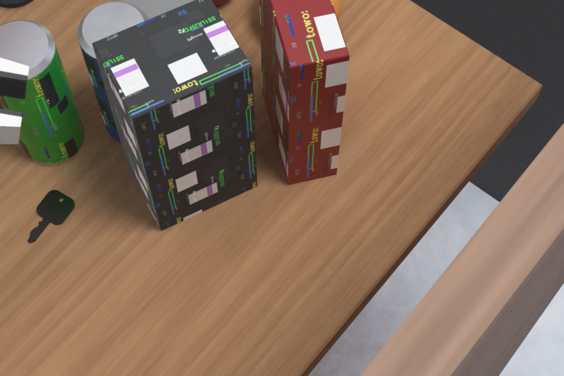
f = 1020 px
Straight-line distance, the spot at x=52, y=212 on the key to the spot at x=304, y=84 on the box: 0.248 meters.
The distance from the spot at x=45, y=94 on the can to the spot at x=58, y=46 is 0.155 meters.
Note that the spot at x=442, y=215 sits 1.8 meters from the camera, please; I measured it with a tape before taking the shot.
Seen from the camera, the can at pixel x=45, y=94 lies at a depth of 0.771 meters.
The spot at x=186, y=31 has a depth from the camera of 0.704 meters.
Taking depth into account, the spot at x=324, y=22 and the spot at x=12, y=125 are 0.33 meters apart.
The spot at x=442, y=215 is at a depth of 1.8 meters.
